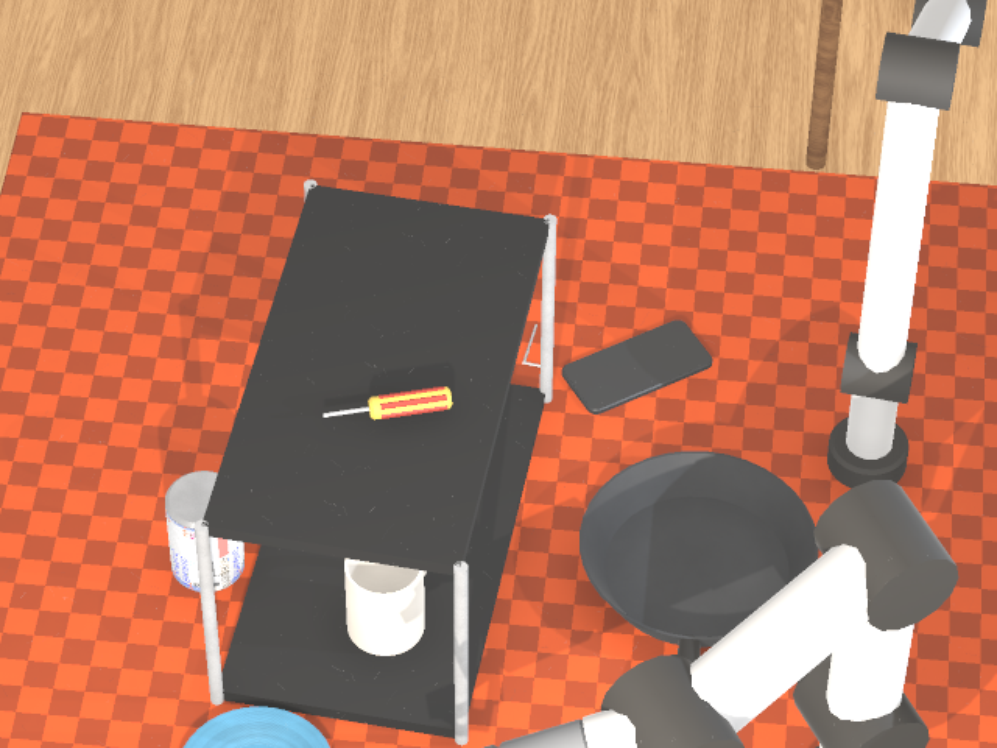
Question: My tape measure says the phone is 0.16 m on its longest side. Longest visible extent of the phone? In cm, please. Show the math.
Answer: Actual span ≈ 16.0 cm (from the question)
There's nothing to calculate: the length is 16.0 cm.
